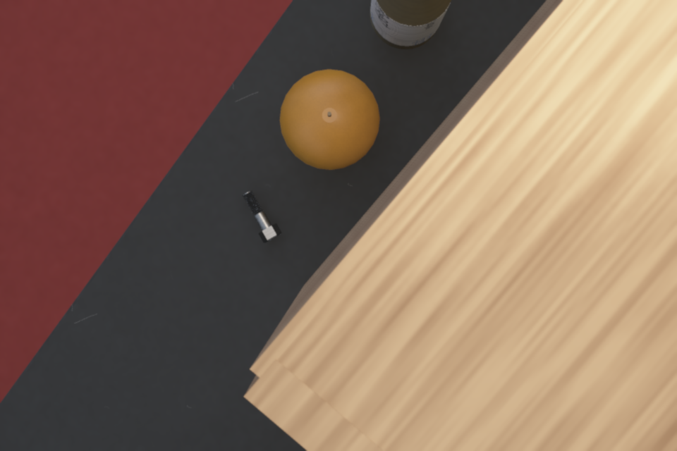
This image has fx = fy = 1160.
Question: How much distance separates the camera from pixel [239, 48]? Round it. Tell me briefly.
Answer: The depth at pixel [239, 48] is 166cm.

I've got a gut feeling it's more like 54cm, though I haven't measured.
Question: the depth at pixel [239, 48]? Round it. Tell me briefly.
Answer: Pixel [239, 48] sits 166cm from the camera.

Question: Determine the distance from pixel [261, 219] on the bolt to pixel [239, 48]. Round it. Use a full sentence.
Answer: The vector from pixel [261, 219] on the bolt to pixel [239, 48] has a length of 92cm.

